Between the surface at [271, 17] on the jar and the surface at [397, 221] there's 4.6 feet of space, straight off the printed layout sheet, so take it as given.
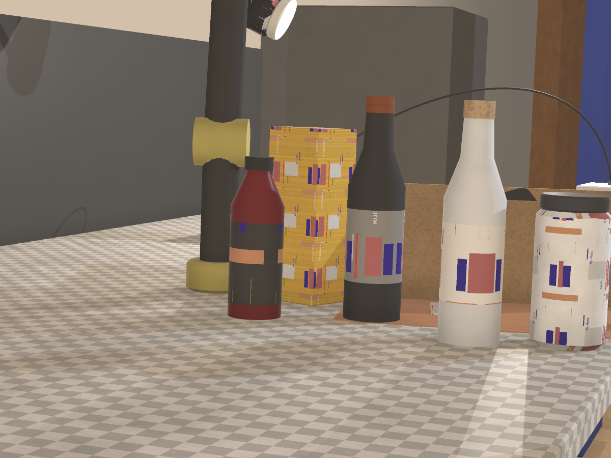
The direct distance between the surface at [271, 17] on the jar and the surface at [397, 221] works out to 4.6 feet.
